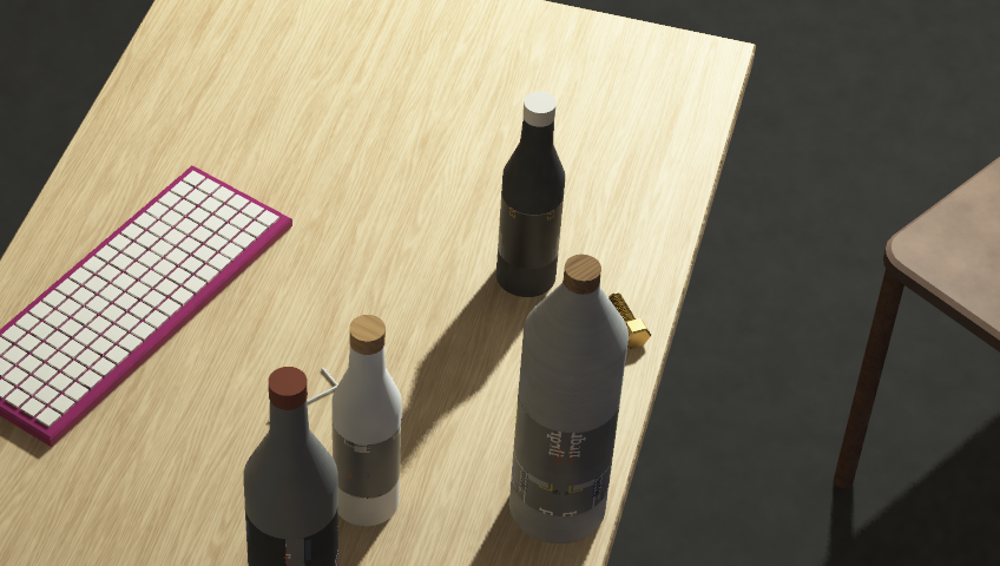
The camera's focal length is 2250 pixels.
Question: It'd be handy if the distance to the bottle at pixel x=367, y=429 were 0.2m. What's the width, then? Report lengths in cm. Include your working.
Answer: Depth ≈ 193.0 cm
Opposite edges: (333, 420), (400, 420)
Size in the image = 400 - 333 = 67 px
Actual size = depth * size in the image / focal length = 193.0 * 67 / 2250 = 5.7 cm
